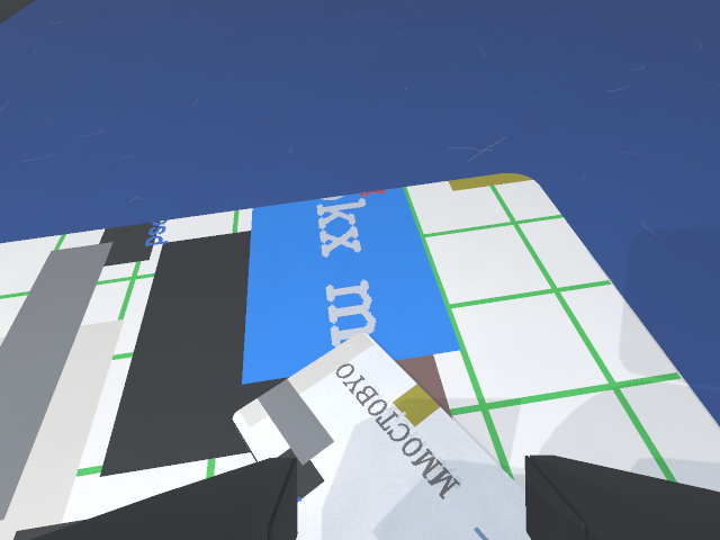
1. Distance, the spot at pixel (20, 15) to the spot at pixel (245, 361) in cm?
~62.3 cm
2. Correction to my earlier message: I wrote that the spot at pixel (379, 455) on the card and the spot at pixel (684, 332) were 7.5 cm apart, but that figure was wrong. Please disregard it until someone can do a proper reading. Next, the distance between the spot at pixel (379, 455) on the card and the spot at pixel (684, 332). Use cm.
~11.3 cm
